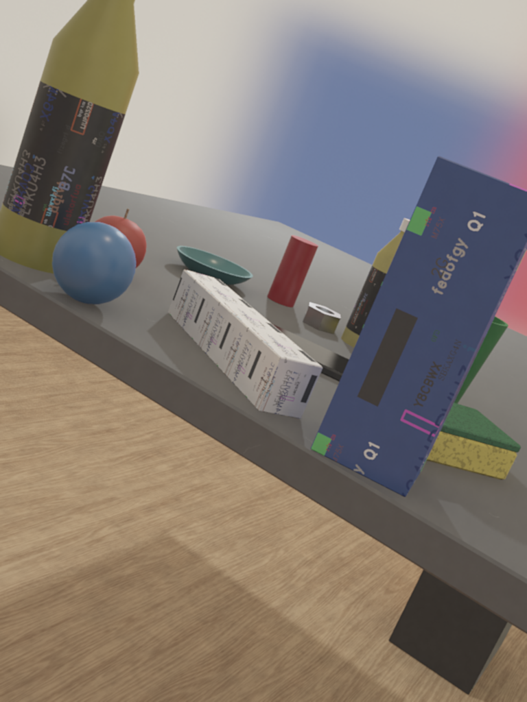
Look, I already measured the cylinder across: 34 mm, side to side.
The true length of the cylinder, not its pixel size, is 81 mm.
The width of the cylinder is 34 mm.
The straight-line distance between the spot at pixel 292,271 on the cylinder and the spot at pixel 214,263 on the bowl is 101 mm.
